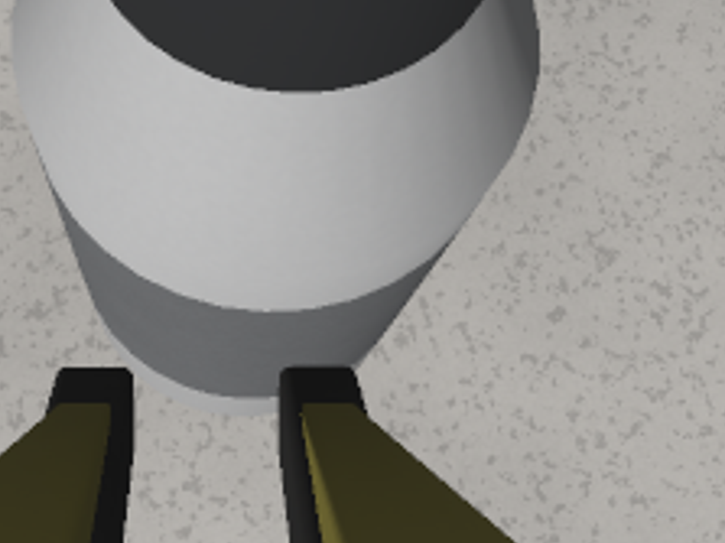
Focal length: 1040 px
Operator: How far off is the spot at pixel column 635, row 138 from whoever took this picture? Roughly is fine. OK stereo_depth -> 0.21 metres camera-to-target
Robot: 0.21 metres
